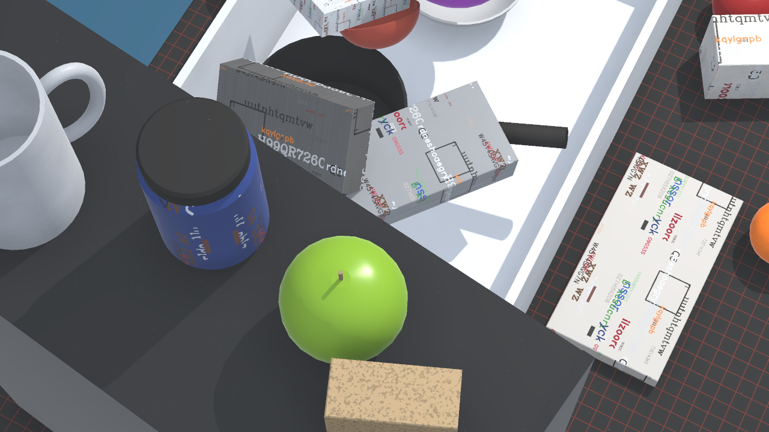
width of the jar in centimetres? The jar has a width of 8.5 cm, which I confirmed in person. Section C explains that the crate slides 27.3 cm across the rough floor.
8.5 cm

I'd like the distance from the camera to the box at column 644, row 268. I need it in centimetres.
179.5 cm

